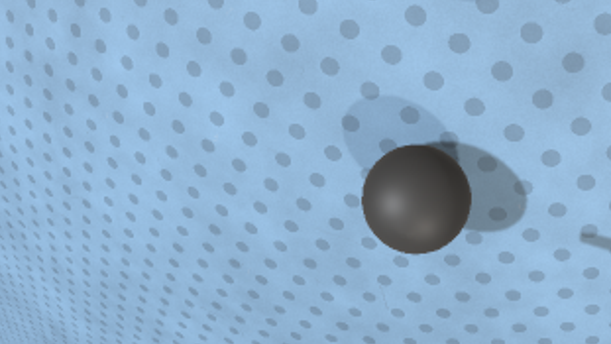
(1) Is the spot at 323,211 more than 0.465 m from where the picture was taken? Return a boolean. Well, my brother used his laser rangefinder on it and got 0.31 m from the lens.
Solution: False
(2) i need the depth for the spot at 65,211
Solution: 0.439 m
